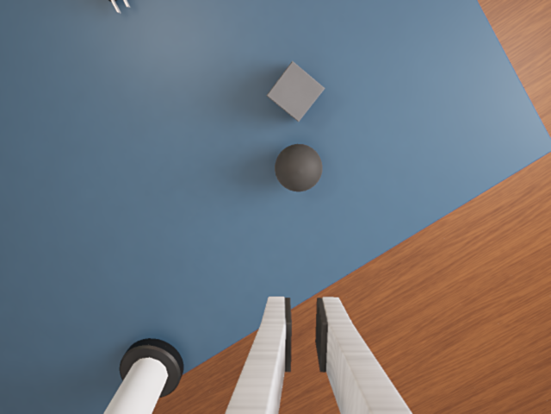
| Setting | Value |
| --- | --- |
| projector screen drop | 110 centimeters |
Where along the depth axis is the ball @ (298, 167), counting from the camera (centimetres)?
approximately 43.1 cm
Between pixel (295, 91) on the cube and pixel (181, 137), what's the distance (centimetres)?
approximately 15.9 cm
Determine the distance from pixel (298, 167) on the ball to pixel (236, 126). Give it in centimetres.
approximately 10.4 cm
